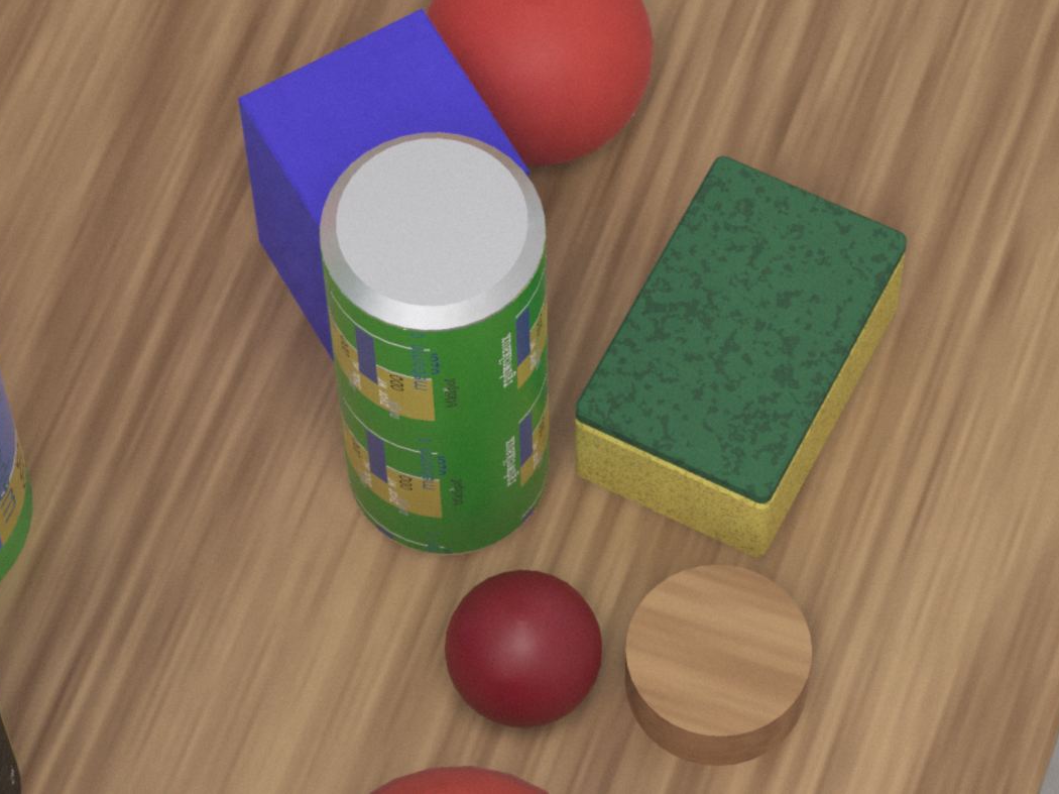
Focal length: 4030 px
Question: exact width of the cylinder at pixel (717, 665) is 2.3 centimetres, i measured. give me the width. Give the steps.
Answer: Real size: about 2.3 cm (from the question)
So the width is 2.3 cm.
